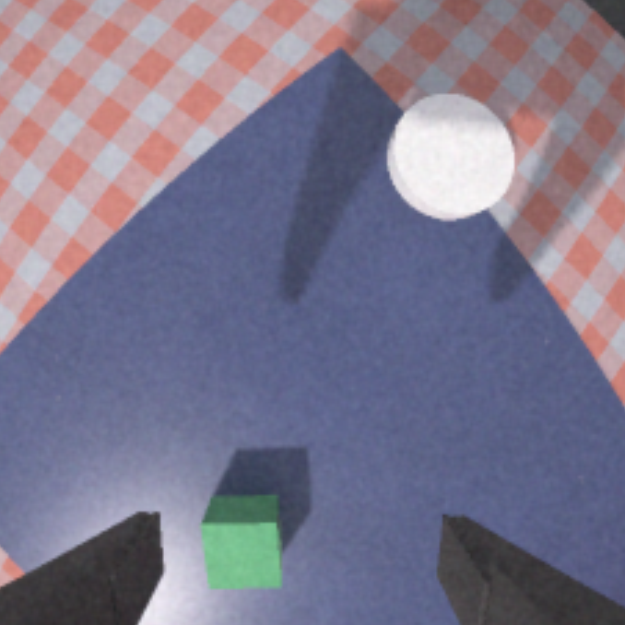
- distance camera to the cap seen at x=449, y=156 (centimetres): 18.7
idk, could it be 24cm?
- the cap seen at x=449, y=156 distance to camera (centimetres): 18.7
